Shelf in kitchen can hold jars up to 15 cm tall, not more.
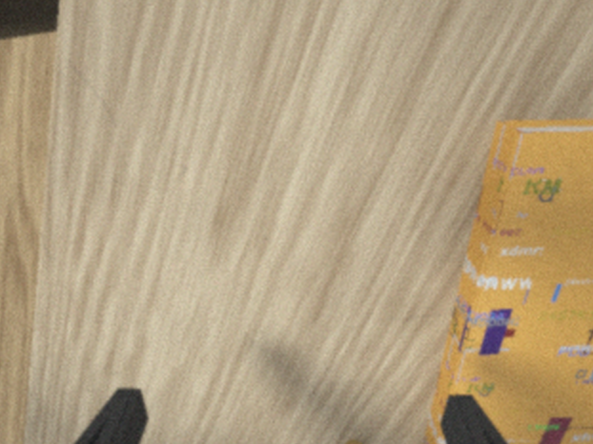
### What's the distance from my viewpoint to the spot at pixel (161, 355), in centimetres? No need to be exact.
approximately 18 cm

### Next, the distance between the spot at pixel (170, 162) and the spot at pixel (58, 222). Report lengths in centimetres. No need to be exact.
approximately 5 cm

